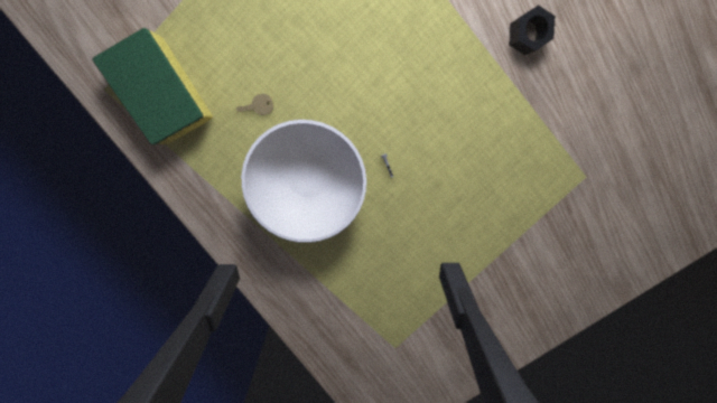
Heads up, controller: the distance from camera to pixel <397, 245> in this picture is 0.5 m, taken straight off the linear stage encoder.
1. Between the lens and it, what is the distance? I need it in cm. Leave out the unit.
50
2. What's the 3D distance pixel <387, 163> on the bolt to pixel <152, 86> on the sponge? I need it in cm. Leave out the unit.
31.1
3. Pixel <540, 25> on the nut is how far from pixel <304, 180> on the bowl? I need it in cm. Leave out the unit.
38.9
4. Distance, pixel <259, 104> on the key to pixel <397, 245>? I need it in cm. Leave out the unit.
28.6
